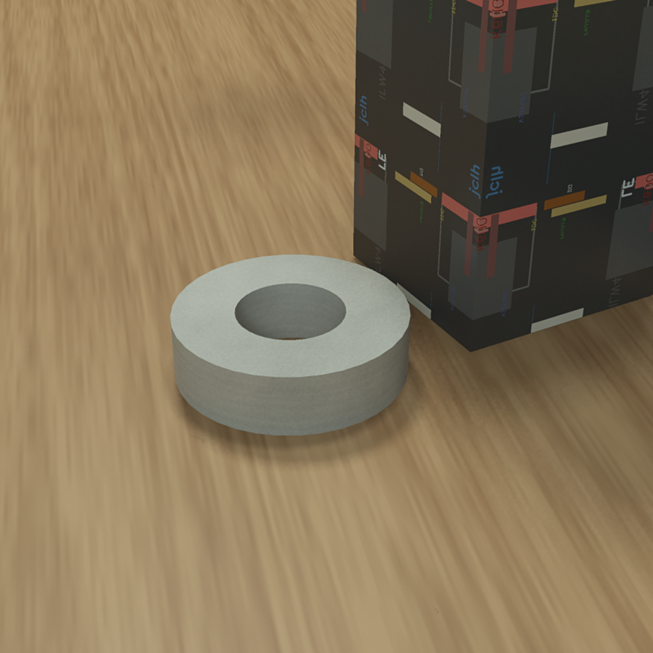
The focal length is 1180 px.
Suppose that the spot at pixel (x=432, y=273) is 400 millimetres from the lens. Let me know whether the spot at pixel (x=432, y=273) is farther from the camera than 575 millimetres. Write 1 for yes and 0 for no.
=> 0
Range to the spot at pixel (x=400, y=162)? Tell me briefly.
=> 400 millimetres.
